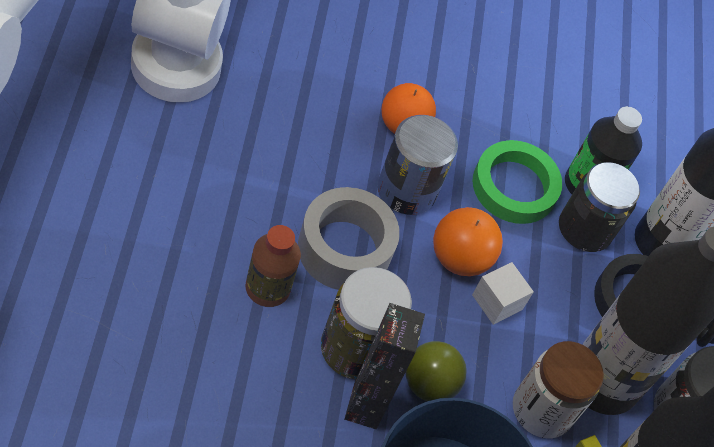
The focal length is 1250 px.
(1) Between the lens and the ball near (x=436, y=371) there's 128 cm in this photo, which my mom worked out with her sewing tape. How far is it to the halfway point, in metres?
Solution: 0.64 metres
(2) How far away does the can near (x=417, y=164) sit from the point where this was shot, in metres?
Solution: approx. 1.36 metres
